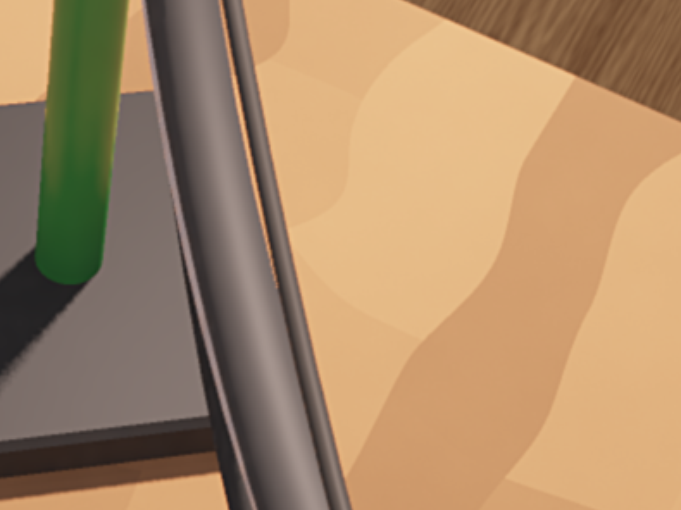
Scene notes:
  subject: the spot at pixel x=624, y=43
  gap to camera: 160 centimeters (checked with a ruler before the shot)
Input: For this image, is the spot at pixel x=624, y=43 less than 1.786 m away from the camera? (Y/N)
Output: Y
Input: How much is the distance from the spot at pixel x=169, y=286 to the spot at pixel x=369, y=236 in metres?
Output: 0.05 m
